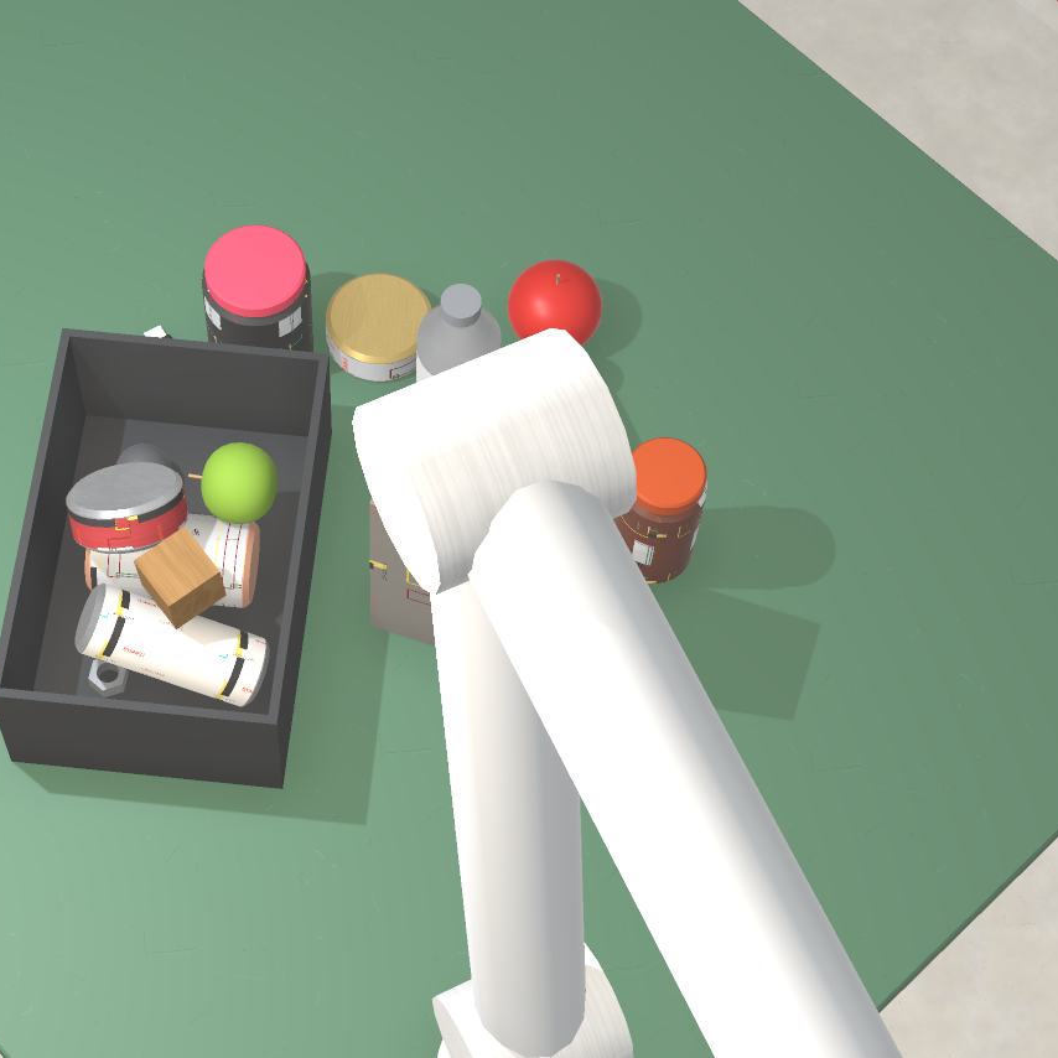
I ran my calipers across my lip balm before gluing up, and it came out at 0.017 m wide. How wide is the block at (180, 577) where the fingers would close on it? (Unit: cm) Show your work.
Distance from the camera ≈ 175.9 cm
Endpoints: (151, 597), (208, 558)
Size in pixels = √((208 - 151)² + (597 - 558)²) = 69 px
Focal length ≈ 2490 px
True size = distance from the camera · size in pixels / focal length = 175.9 · 69 / 2490 = 4.9 cm
